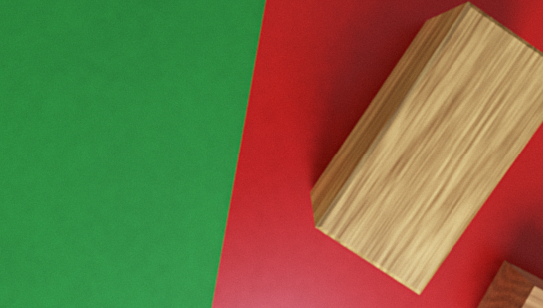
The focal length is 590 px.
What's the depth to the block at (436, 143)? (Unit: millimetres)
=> roughly 179 millimetres
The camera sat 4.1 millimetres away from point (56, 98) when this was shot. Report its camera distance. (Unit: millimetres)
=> I think there's been a mix-up: it looks like 243 millimetres, not 4.1 millimetres.
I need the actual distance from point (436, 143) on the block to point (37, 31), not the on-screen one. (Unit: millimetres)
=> roughly 164 millimetres
